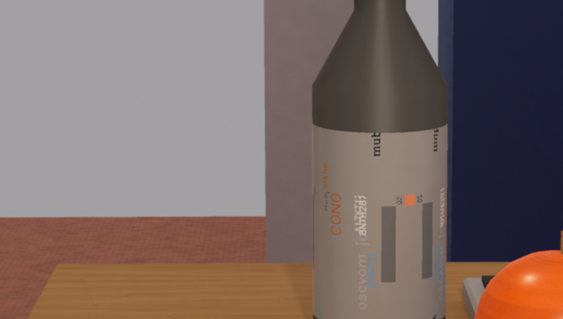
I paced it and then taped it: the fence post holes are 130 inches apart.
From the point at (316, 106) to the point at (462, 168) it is 122.1 inches.
